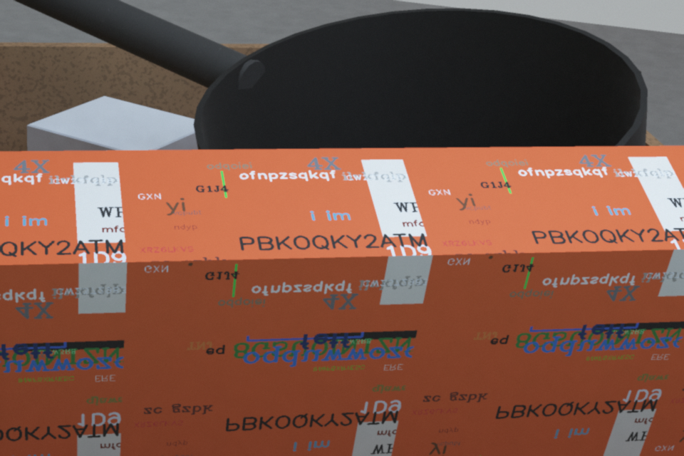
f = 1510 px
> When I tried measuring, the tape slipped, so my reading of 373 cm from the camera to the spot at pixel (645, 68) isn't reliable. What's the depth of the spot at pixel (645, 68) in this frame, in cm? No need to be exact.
approximately 475 cm
